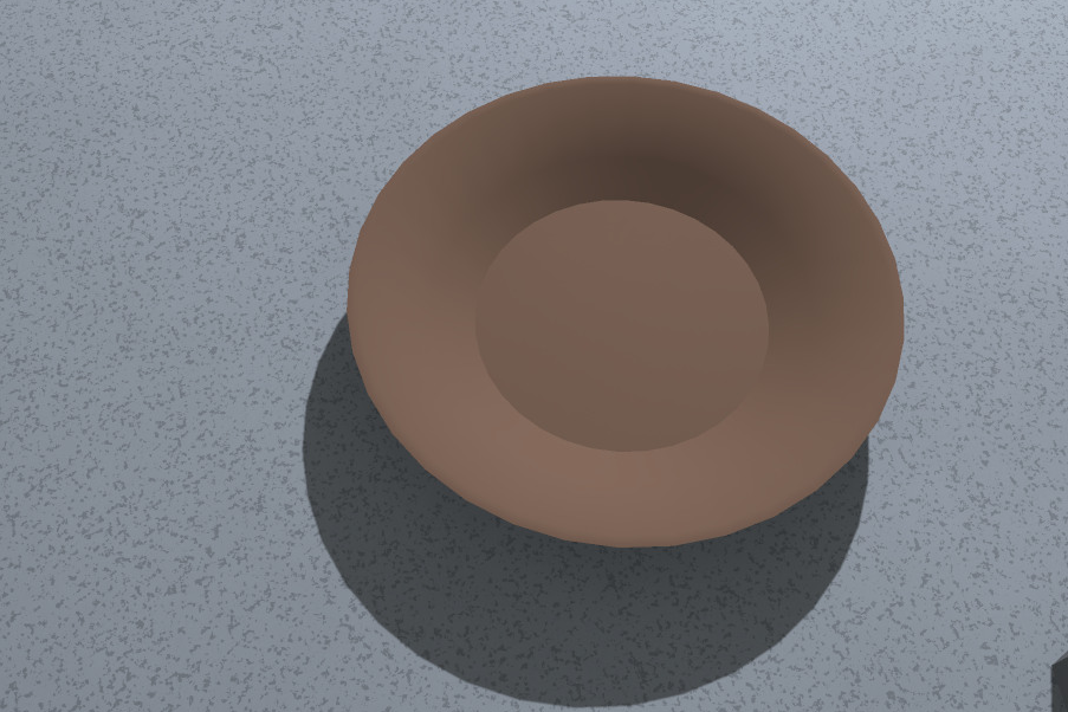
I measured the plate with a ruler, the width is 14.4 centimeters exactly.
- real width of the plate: 14.4 centimeters
